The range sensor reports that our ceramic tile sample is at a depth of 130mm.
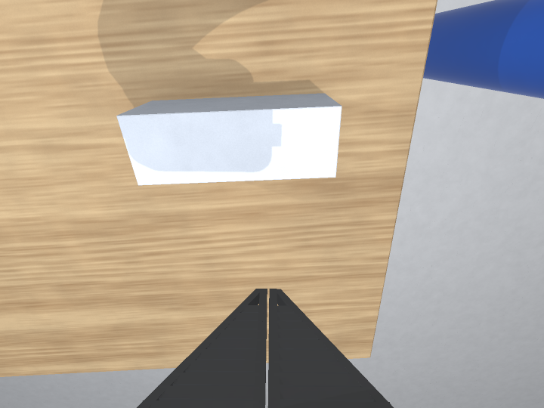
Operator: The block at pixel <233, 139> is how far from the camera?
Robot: The depth is 187mm.
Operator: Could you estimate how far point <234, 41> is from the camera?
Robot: 213mm, roughly.
